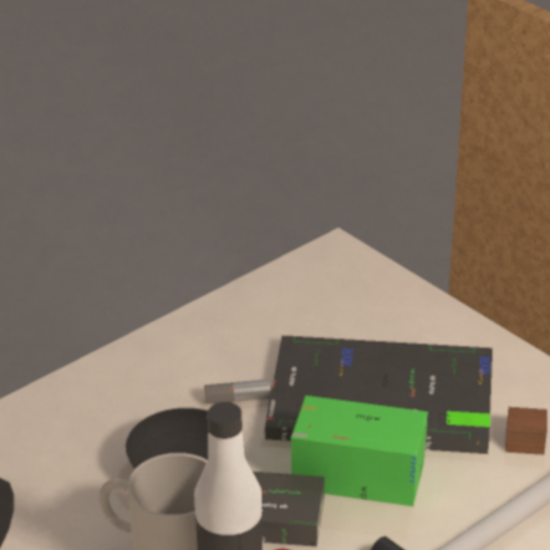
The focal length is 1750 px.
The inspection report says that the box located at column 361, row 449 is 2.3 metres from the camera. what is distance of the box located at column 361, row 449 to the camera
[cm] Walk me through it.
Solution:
Distance = 230.0 cm (from the question)
Answer: 230.0 cm
